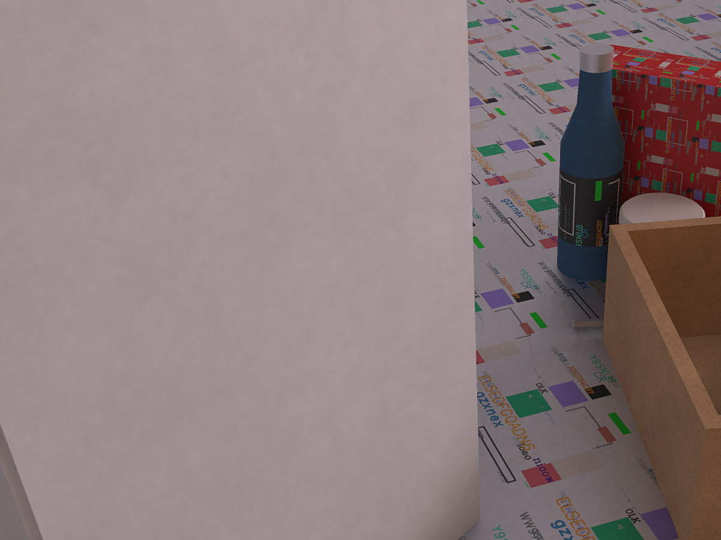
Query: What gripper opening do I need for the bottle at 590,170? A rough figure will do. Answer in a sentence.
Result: The bottle at 590,170 has a width of 6 cm.
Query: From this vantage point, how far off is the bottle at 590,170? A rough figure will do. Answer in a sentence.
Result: The camera is separated from the bottle at 590,170 by 91 cm.
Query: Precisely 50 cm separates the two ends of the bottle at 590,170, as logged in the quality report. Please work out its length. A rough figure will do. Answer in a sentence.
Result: The longest visible dimension of the bottle at 590,170 is 50 cm.
